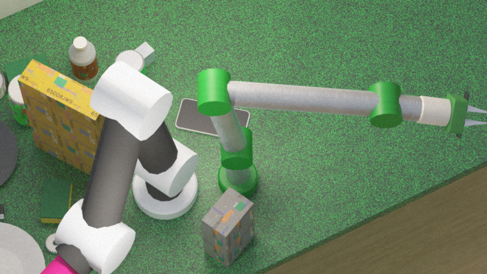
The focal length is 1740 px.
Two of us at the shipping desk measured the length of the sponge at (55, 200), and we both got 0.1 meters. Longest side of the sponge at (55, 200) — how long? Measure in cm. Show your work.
Actual size: about 10.0 cm, as given
There's nothing to calculate: the length is 10.0 cm.
